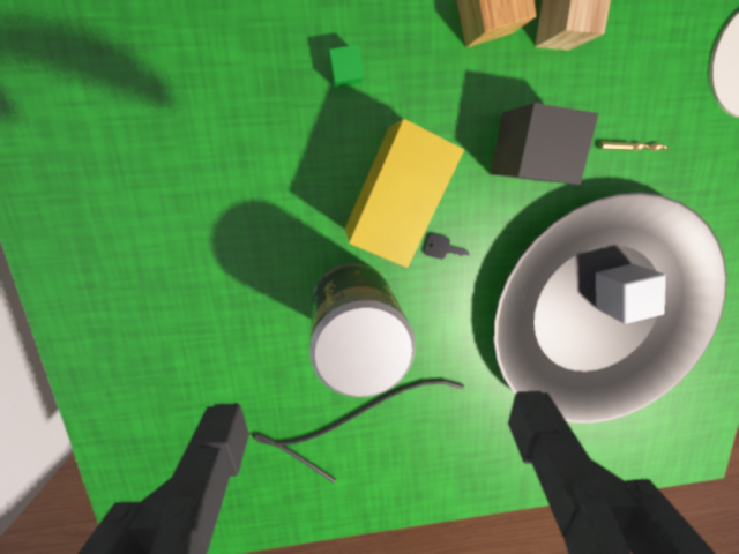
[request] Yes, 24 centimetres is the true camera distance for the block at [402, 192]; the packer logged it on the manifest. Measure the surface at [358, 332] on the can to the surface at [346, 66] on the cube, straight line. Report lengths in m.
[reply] 0.172
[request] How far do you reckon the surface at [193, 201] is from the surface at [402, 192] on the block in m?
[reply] 0.154
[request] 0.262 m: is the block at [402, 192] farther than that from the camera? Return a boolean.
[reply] false
